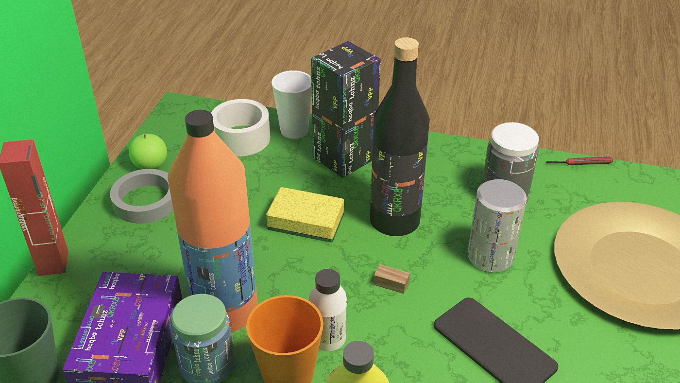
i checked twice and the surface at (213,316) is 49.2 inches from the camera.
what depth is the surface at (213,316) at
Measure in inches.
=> Using the given value, 49.2 inches.
